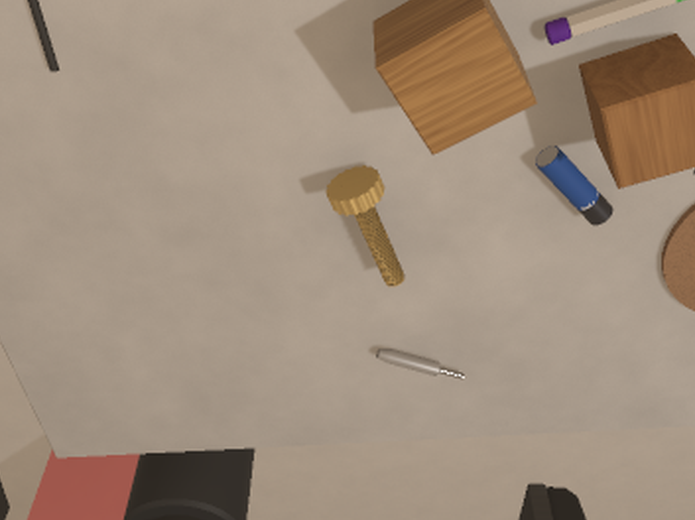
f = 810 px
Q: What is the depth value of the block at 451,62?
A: 33 centimeters
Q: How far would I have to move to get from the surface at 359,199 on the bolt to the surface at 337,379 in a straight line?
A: 16 centimeters
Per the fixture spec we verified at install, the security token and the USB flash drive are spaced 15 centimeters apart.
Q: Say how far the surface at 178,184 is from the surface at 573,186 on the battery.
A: 20 centimeters
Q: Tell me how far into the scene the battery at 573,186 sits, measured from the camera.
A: 41 centimeters
